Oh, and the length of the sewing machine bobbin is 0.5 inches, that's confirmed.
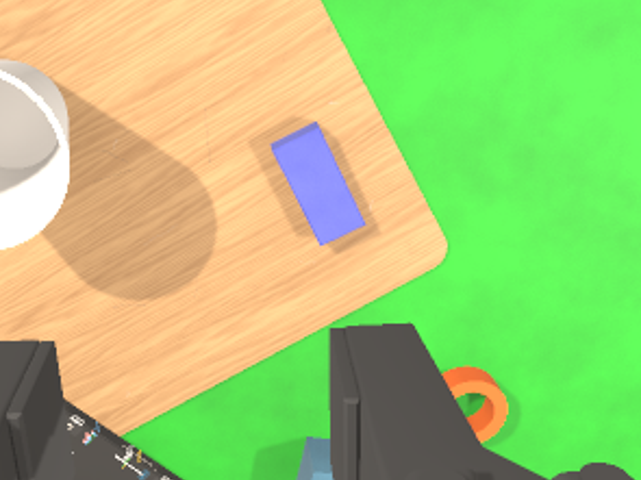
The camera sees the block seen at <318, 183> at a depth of 19.3 inches.
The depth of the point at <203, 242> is 20.1 inches.
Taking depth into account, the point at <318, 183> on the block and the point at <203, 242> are 3.1 inches apart.
